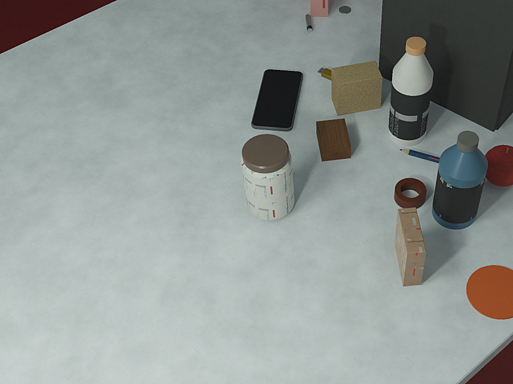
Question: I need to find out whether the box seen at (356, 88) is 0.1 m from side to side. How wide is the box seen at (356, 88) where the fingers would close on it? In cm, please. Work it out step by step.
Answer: Distance from the camera ≈ 129.3 cm
Opposite edges: (331, 92), (381, 83)
Size in pixels = √((381 - 331)² + (92 - 83)²) = 51 px
Focal length ≈ 760 px
Physical size = distance from the camera · size in pixels / focal length = 129.3 · 51 / 760 = 8.7 cm
